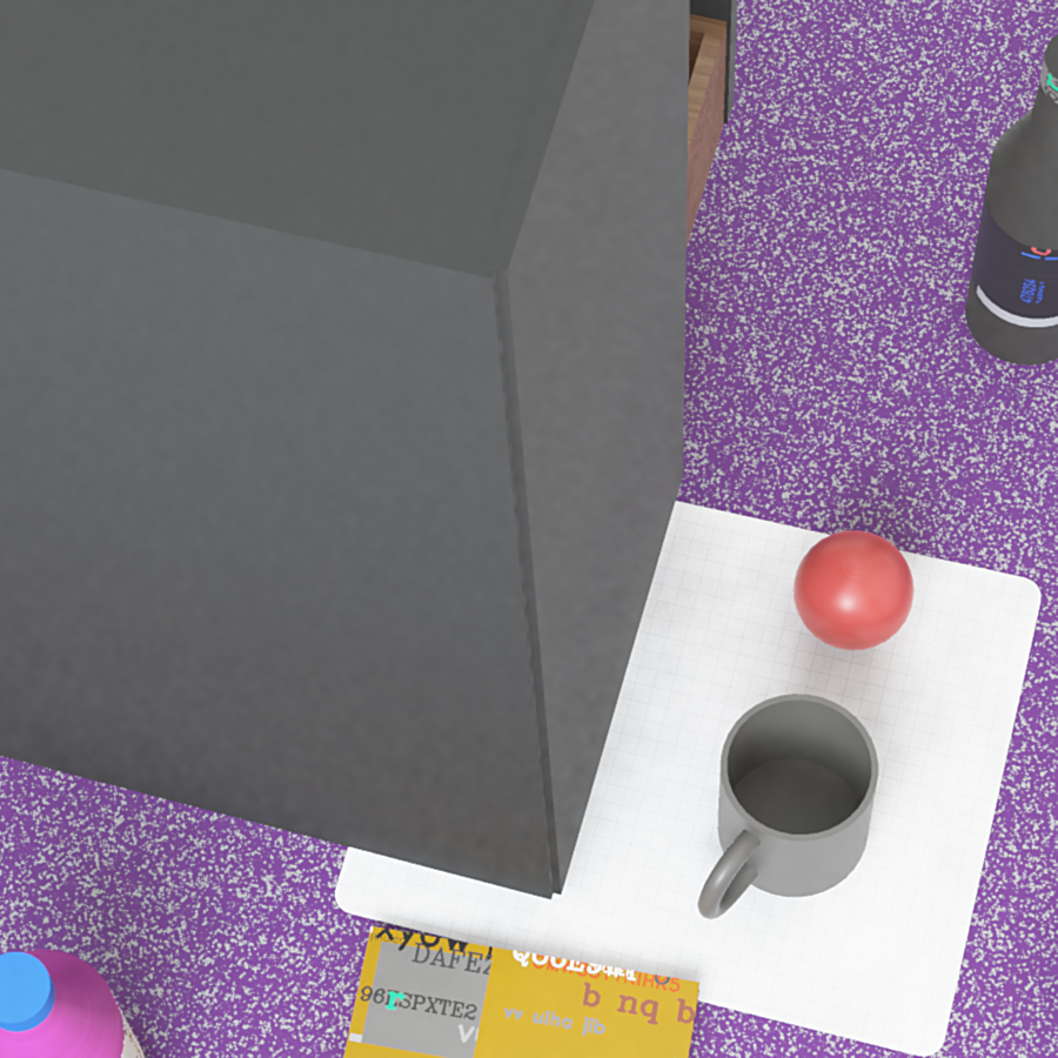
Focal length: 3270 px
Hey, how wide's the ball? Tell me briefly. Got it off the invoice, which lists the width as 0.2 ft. The physical width of the ball comes out to 0.2 ft.
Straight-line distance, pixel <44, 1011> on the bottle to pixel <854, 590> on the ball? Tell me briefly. Straight-line distance, pixel <44, 1011> on the bottle to pixel <854, 590> on the ball: 1.6 ft.
